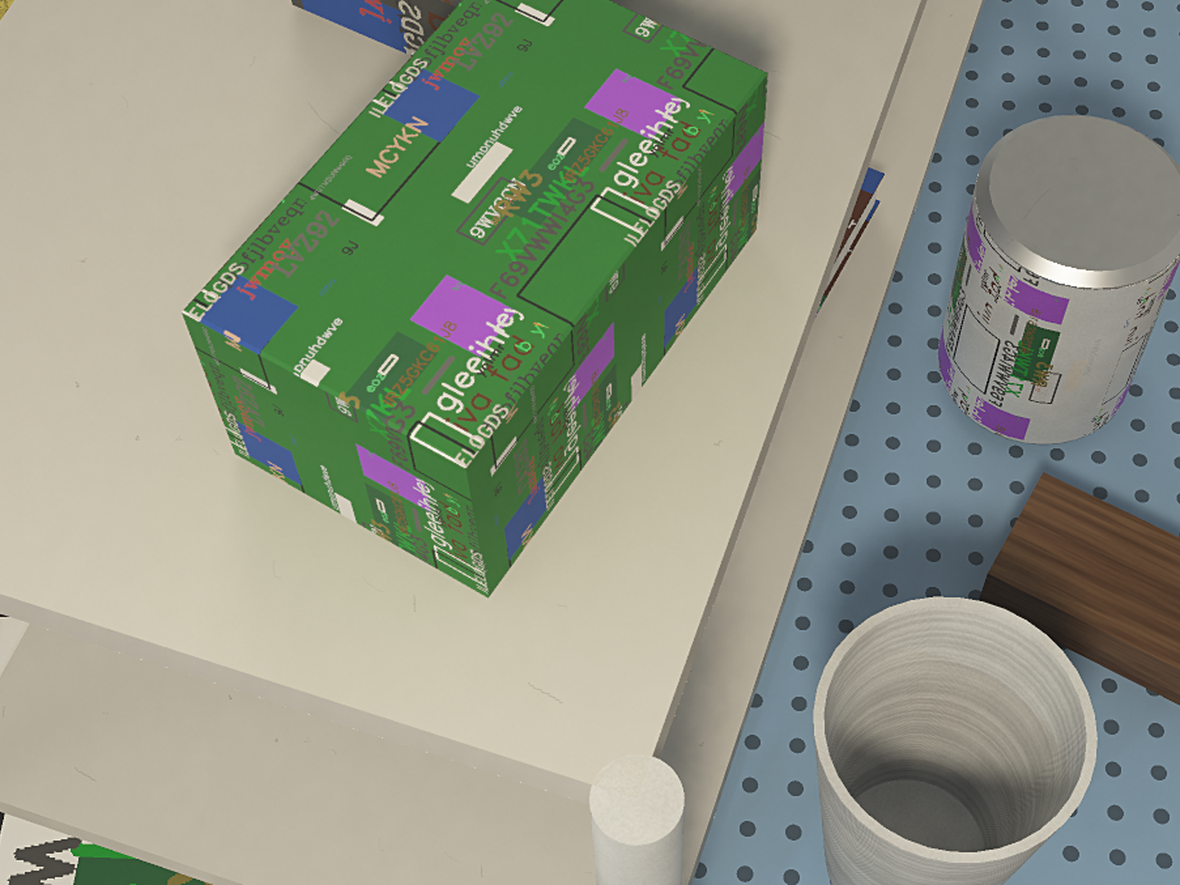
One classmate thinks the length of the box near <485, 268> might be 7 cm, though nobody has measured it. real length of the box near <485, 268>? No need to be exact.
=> Approximately 14 cm.
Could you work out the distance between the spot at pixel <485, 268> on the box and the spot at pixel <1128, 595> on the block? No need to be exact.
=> Approximately 33 cm.
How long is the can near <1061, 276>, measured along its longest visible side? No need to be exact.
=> Approximately 12 cm.
